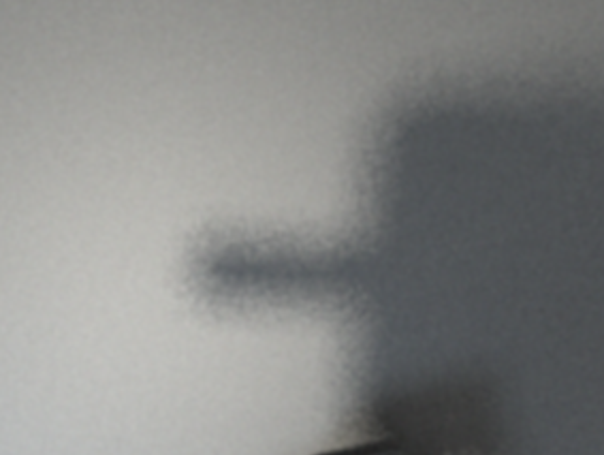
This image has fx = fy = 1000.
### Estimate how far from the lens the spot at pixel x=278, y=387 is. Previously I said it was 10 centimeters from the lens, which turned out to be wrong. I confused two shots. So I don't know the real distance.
23 centimeters

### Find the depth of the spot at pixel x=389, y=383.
23 centimeters

